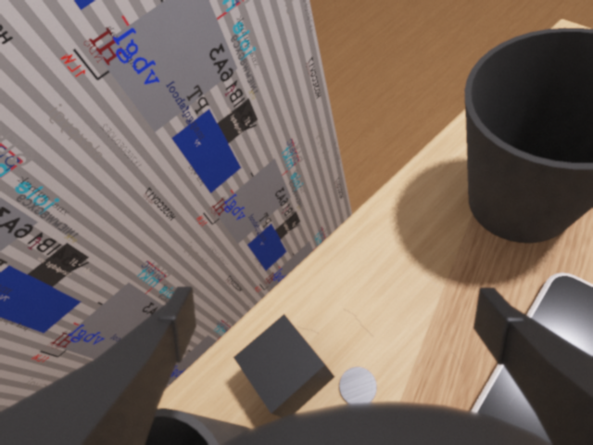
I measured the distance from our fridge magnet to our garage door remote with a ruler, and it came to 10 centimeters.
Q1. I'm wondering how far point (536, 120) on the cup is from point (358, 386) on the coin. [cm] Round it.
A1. 19

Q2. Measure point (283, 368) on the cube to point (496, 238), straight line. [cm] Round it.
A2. 15

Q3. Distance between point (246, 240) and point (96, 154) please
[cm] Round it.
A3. 38

